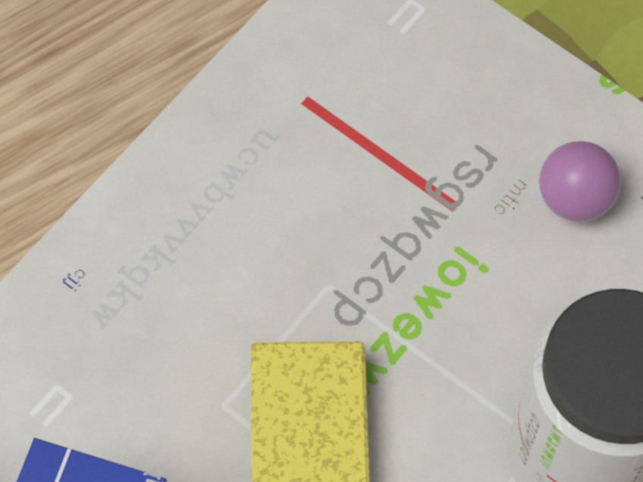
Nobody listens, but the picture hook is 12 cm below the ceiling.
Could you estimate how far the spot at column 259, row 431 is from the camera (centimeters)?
Around 102.8 cm.
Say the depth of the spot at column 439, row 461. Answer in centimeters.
Around 105 cm.
